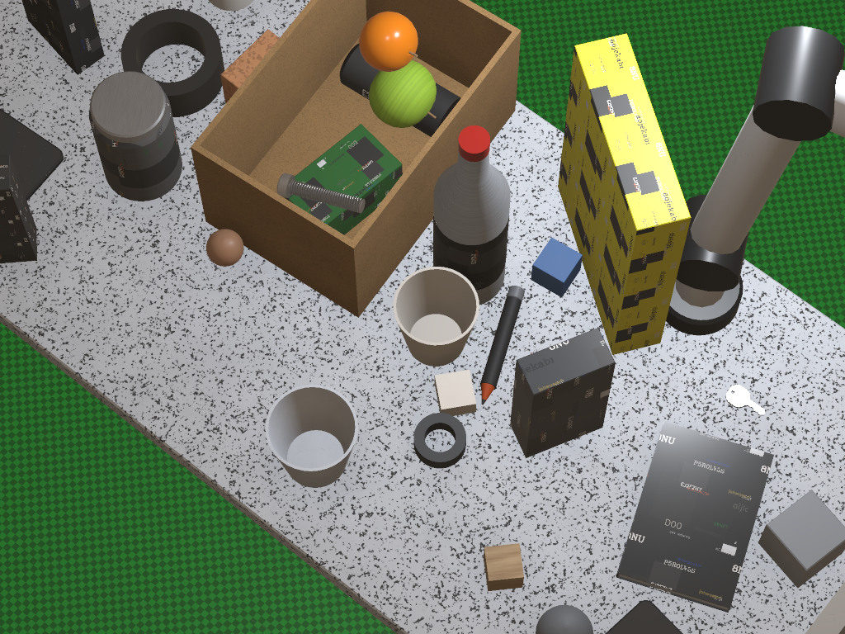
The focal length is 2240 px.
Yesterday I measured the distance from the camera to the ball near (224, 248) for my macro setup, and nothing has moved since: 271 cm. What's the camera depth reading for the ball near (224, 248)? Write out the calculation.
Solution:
Depth = 271.0 cm, as given
So the depth is 271.0 cm.
